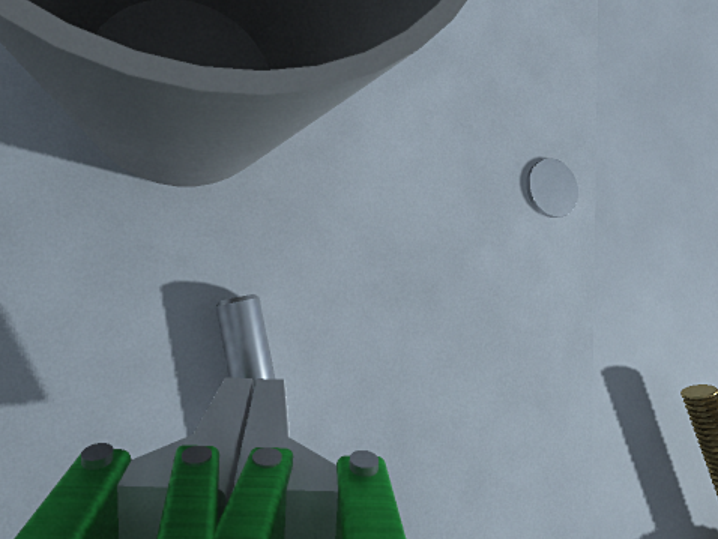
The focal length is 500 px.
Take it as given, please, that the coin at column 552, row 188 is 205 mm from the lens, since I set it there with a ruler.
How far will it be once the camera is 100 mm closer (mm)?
105 mm

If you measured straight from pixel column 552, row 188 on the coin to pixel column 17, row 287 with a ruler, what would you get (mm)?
around 189 mm

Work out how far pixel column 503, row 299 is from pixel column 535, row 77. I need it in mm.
around 94 mm

